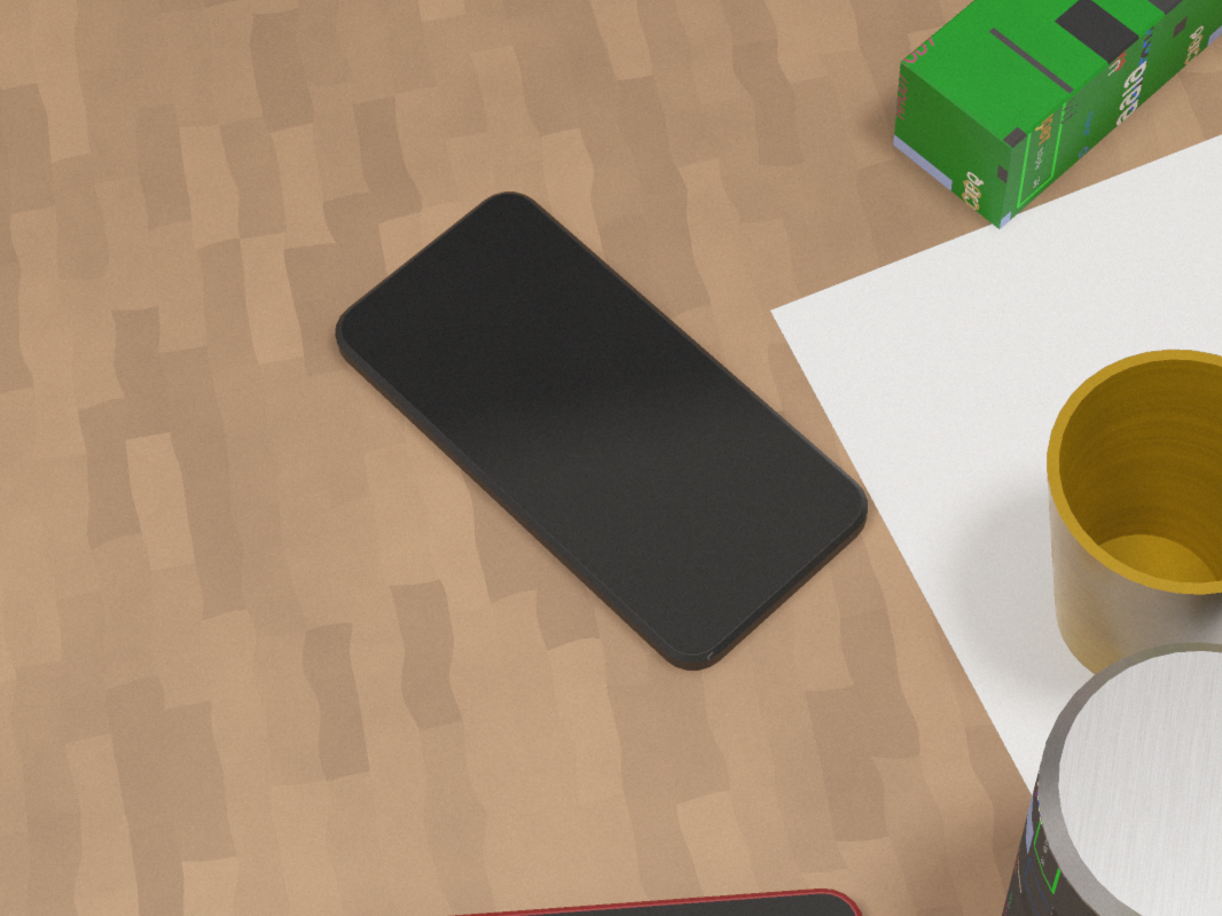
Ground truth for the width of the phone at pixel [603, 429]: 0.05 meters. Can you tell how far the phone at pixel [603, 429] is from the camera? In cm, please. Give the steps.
Real span = 5.0 cm, as given
Edges: (514, 517), (686, 332)
Span in the image = sqrt((686 - 514)^2 + (517 - 332)^2) = 253 px
Focal length: about 2750 px
Distance from the camera = focal length * real span / span in the image = 2750 * 5.0 / 253 = 54.3 cm
